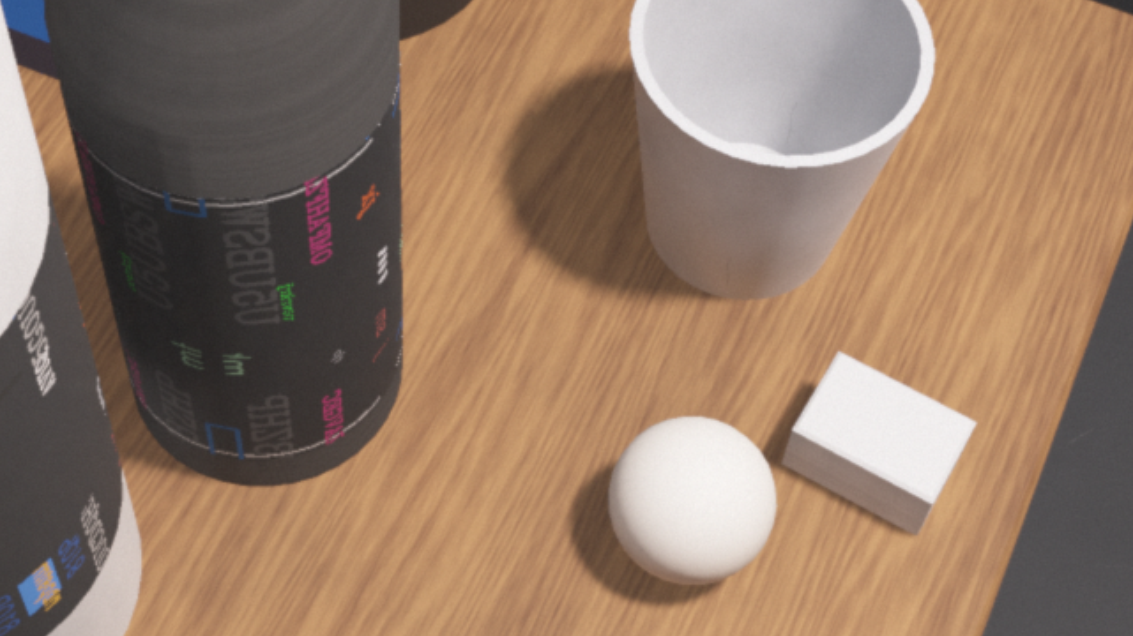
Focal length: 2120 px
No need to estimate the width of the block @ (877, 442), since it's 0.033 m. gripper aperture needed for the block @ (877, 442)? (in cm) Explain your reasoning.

True size ≈ 3.3 cm, as given
Answer: 3.3 cm
